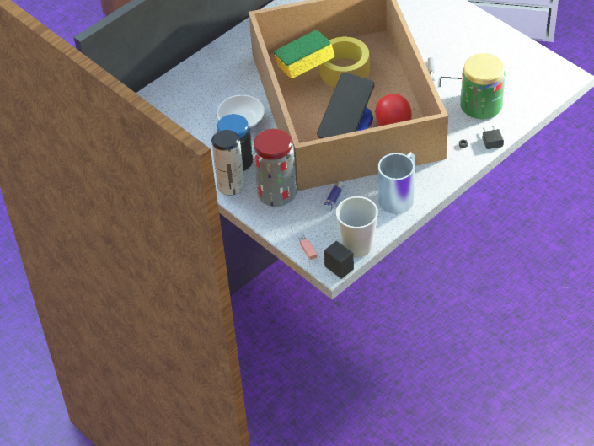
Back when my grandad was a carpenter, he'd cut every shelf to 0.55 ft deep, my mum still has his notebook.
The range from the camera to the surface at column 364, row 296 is 12.3 ft.
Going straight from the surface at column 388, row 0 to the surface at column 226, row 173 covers 1.8 ft.
